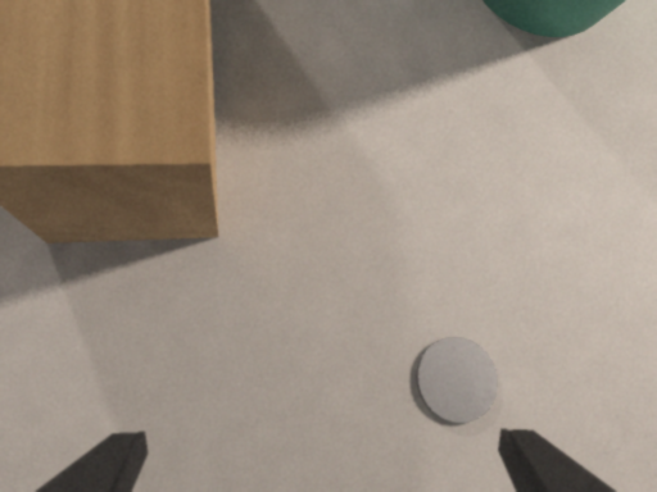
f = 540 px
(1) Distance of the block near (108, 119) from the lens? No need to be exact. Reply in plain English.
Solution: The block near (108, 119) sits about 11cm away.
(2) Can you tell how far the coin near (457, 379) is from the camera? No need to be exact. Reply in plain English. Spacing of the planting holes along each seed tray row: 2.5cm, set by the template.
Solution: 16cm.
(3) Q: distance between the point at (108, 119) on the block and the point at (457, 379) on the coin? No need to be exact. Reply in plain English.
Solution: I'd say 12cm.
